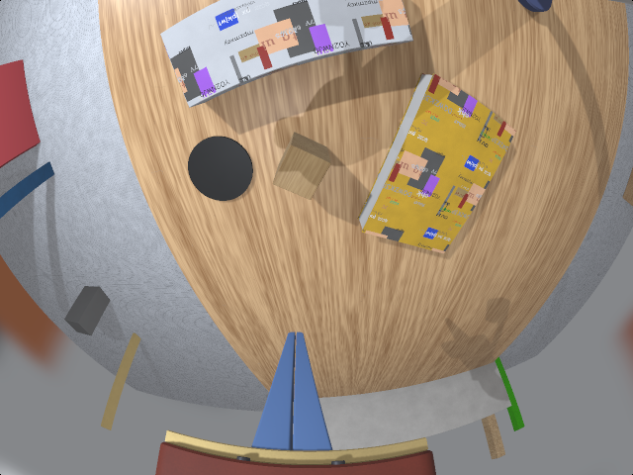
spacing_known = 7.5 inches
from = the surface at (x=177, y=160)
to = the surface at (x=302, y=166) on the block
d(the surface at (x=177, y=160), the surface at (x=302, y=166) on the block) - 7.5 inches.
